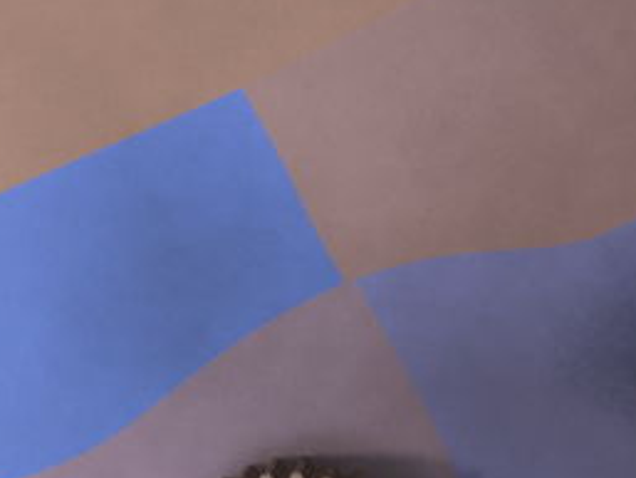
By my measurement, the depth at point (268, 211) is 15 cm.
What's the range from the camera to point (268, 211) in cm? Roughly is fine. 15 cm
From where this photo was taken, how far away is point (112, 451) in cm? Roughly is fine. approx. 15 cm
